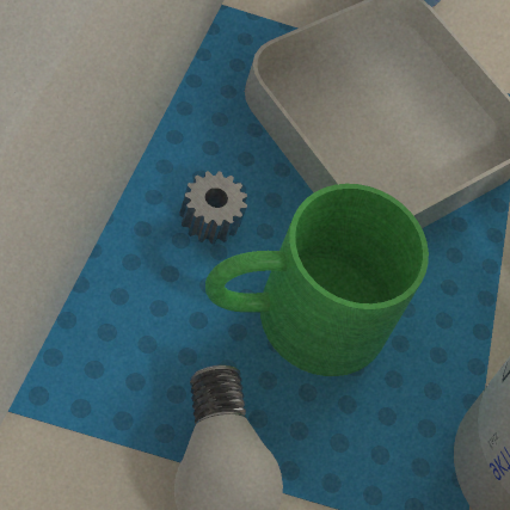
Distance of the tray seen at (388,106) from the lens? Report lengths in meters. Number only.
0.817
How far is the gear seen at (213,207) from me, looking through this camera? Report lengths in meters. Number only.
0.724
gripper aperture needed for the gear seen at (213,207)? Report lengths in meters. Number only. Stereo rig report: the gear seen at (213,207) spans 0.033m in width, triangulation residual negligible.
0.033
